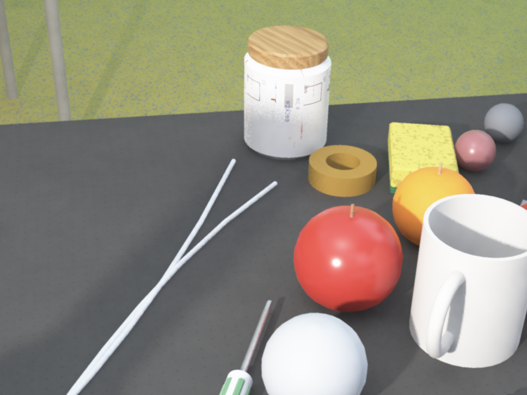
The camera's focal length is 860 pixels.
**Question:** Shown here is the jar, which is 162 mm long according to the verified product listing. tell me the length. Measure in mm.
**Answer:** The longest visible dimension of the jar is 162 mm.

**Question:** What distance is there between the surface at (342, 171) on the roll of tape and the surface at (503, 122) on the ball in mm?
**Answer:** The distance from the surface at (342, 171) on the roll of tape to the surface at (503, 122) on the ball is 242 mm.

